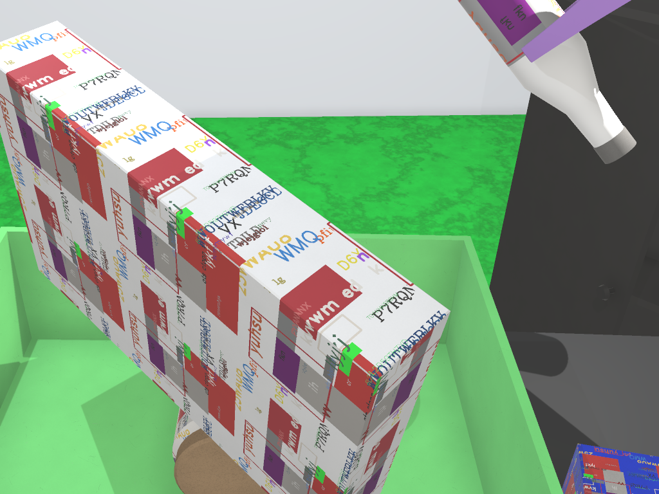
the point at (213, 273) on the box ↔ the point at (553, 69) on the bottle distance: 365 millimeters
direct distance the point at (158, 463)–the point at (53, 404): 114 millimeters
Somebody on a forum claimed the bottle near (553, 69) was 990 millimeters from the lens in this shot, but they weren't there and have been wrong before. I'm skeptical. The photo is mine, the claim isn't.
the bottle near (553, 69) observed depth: 589 millimeters
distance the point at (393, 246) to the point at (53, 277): 277 millimeters
